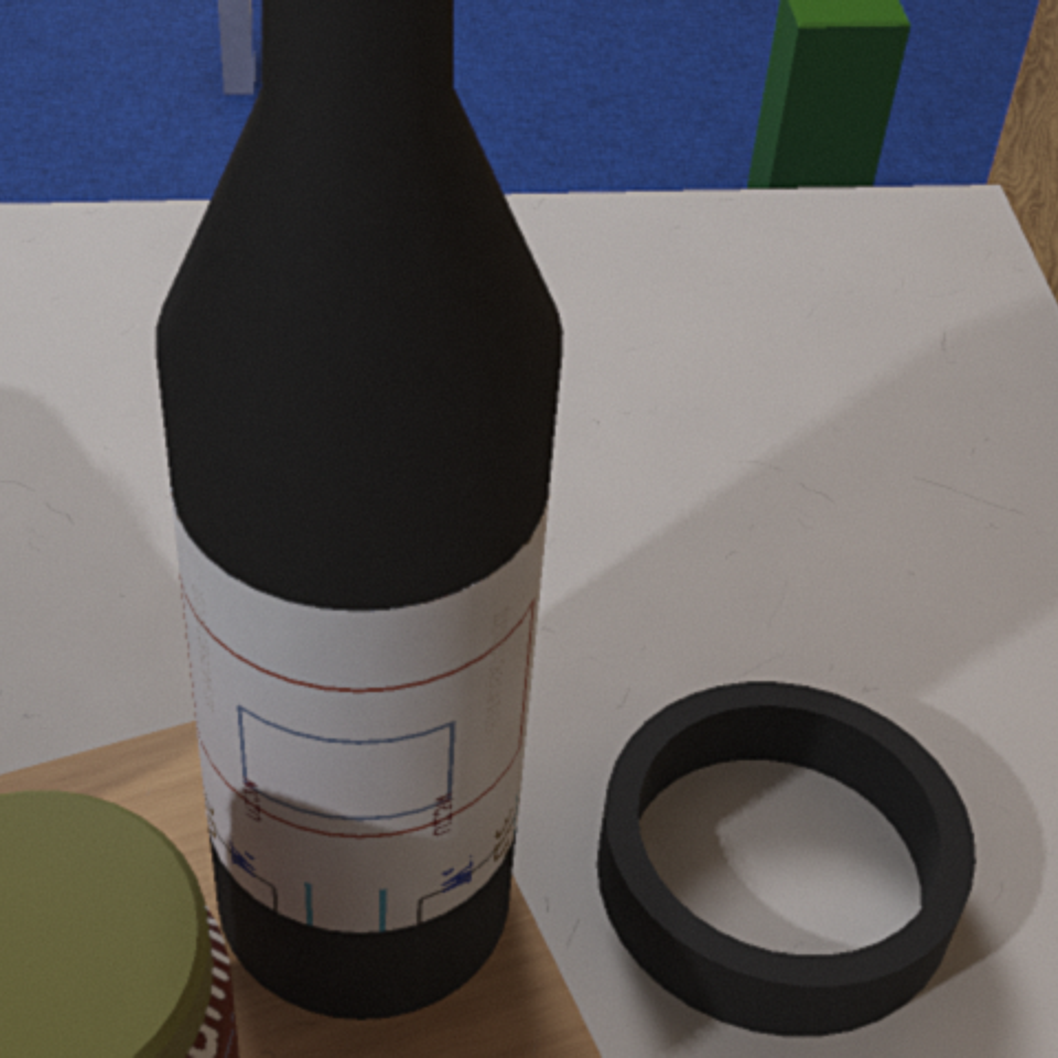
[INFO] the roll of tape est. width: 9 cm
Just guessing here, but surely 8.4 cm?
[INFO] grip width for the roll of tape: 9 cm
